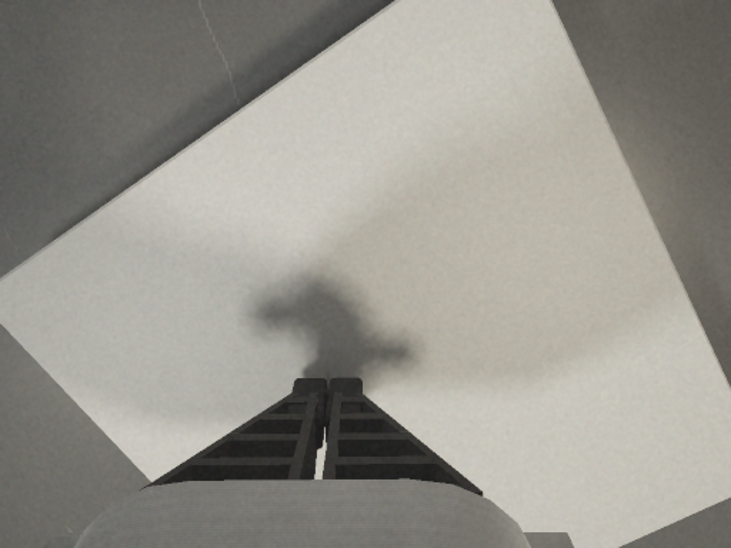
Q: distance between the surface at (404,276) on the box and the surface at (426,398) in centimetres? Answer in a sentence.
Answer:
The direct distance between the surface at (404,276) on the box and the surface at (426,398) works out to 4 cm.
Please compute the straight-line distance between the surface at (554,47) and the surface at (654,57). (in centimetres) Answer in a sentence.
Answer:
In the real scene, the surface at (554,47) and the surface at (654,57) are separated by 5 cm, point to point.
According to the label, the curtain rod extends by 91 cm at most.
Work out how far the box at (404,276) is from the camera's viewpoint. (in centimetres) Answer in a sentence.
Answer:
The box at (404,276) is at a depth of 13 cm.
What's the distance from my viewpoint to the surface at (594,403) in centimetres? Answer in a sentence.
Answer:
The surface at (594,403) is at a depth of 15 cm.
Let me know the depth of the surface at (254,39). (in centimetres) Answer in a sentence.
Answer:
The camera sees the surface at (254,39) at a depth of 14 cm.
